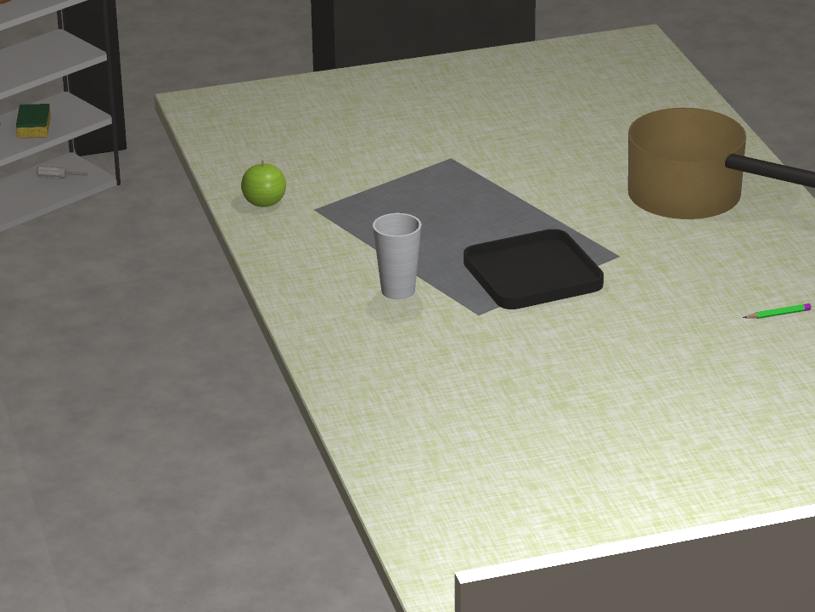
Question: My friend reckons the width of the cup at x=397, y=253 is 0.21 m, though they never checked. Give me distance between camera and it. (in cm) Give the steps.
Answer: Physical span: about 5.5 cm
Edges: (377, 256), (418, 256)
Apparent span = 418 - 377 = 41 px
Focal length: about 2610 px
Distance = focal length * physical span / apparent span = 2610 * 5.5 / 41 = 350.1 cm
